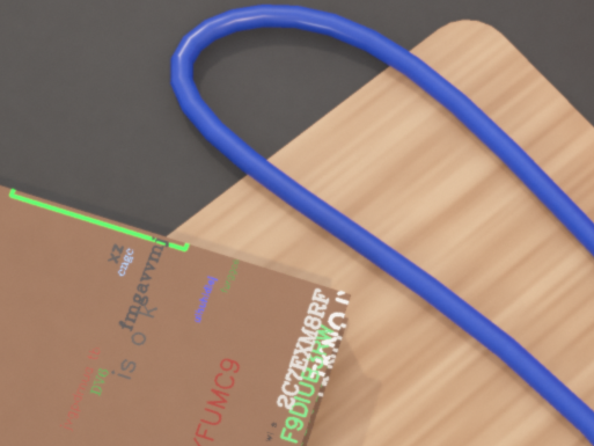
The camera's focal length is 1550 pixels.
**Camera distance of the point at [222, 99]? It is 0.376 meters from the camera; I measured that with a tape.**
0.376 meters.

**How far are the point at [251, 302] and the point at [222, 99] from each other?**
~0.062 meters.

